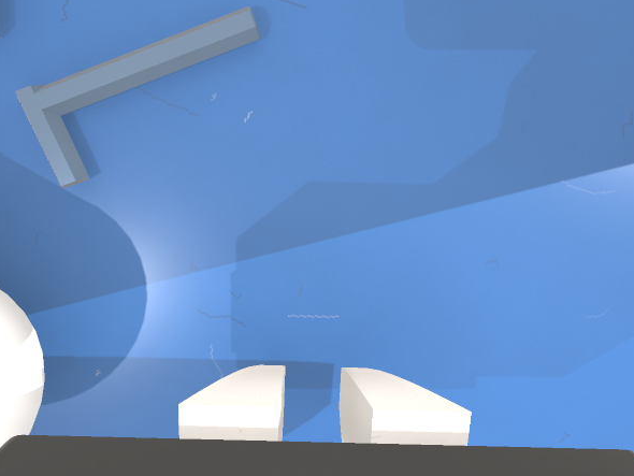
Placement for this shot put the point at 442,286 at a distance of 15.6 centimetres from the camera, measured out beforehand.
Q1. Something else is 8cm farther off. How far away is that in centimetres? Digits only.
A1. 23.6

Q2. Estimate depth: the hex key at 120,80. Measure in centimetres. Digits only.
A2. 12.7

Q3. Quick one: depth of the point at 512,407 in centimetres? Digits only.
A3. 16.8

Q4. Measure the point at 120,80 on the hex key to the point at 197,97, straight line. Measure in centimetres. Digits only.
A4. 2.4

